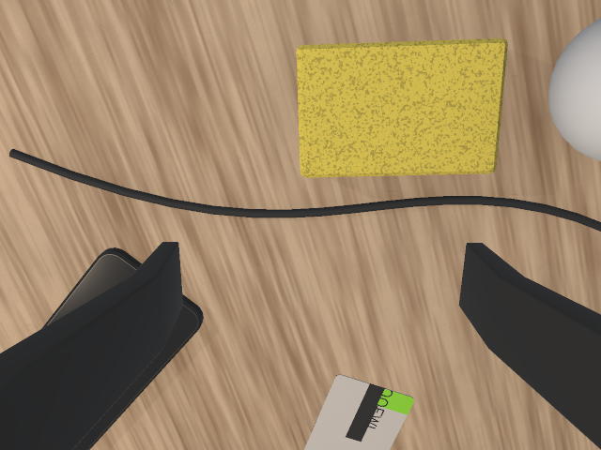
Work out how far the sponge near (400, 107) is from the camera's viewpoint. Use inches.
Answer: 9.4
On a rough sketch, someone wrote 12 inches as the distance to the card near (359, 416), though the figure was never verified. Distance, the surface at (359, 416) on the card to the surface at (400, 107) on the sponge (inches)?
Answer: 8
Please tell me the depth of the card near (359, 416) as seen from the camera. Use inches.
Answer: 12.9
